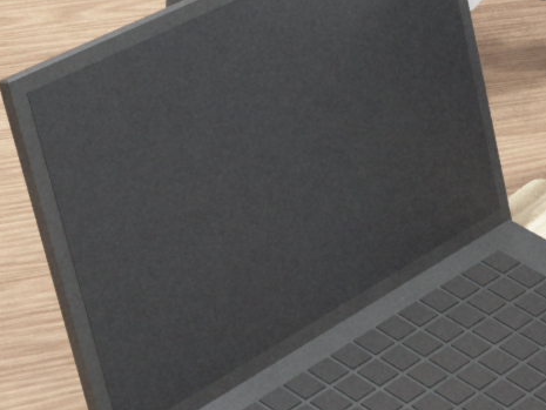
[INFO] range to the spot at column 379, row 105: 118.5 cm
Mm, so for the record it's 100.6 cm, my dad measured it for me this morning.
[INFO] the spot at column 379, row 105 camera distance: 100.6 cm
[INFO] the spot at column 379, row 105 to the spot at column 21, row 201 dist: 19.7 cm
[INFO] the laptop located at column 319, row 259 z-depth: 98.4 cm
